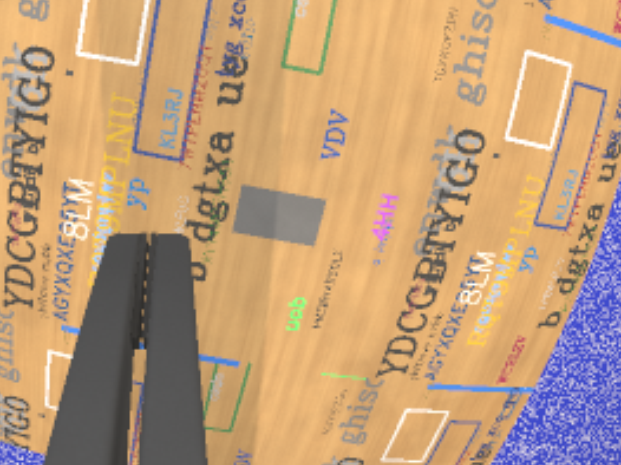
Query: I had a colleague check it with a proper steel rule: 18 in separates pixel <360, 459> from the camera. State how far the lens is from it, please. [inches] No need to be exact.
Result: 18 in
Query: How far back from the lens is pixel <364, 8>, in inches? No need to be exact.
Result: 12 in
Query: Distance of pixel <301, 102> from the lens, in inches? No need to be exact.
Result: 13 in
